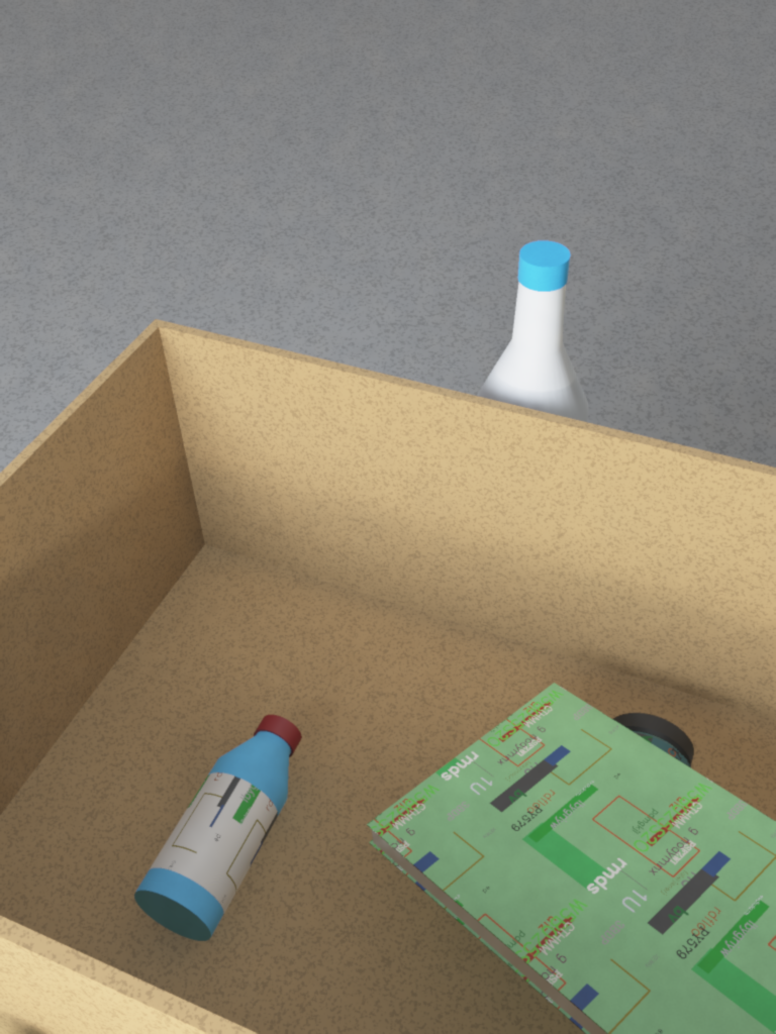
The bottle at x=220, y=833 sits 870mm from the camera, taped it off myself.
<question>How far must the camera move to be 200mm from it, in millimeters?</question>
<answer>670</answer>
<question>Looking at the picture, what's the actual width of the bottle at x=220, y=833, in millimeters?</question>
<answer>69</answer>
